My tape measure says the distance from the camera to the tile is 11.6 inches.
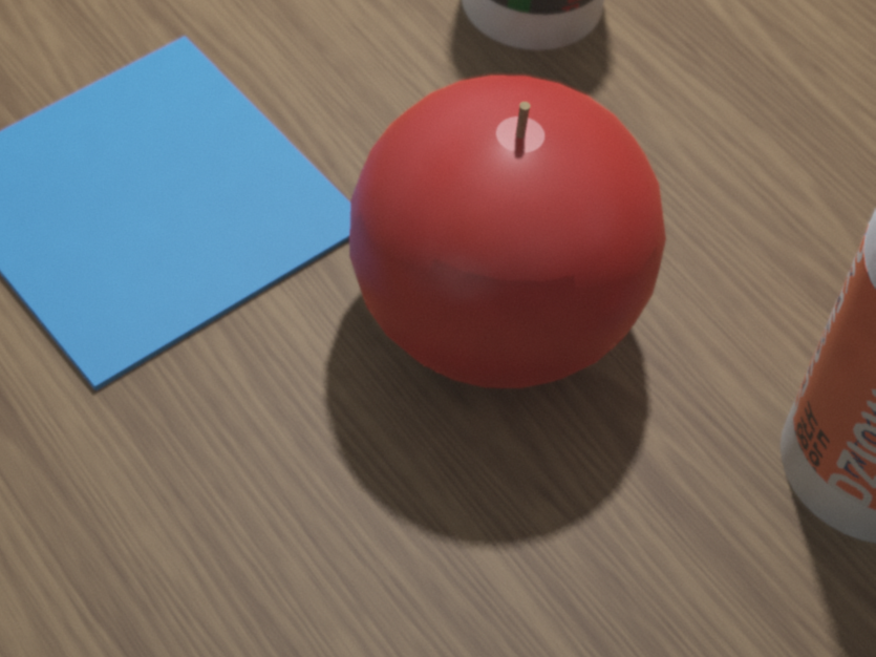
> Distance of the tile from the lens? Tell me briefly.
You said it's 11.6 inches.
